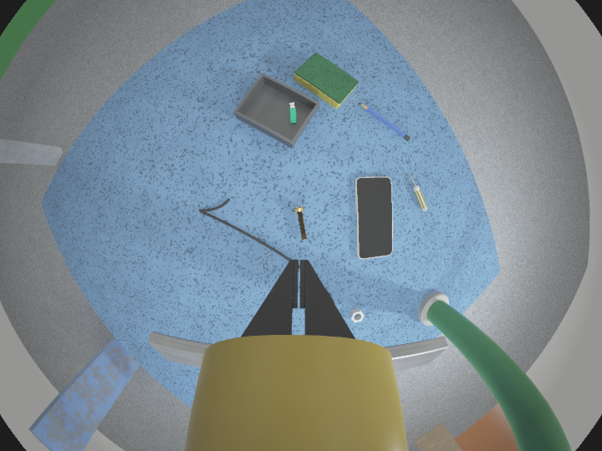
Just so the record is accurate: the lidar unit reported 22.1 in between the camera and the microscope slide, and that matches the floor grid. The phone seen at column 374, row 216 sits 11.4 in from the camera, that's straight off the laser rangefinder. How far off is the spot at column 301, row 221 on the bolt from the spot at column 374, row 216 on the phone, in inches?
3.9 in
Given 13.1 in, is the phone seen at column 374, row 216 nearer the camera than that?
Yep.
